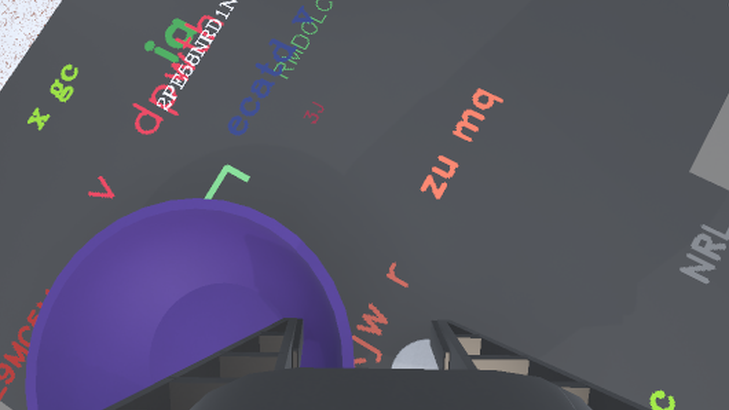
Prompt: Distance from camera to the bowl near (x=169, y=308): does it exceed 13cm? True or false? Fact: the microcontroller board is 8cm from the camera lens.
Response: True.

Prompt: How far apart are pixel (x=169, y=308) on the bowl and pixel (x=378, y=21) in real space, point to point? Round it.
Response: I get 12cm.

